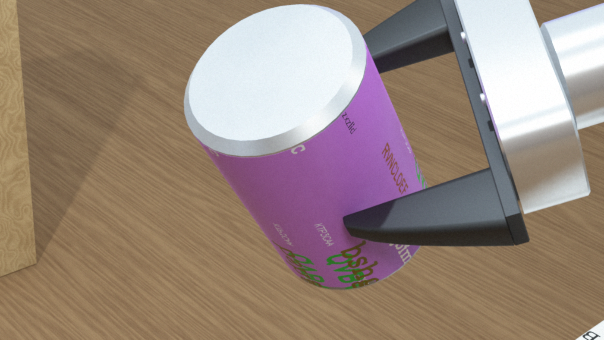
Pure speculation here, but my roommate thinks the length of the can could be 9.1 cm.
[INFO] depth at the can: 33.9 cm
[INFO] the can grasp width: 7.1 cm
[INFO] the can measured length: 12.5 cm
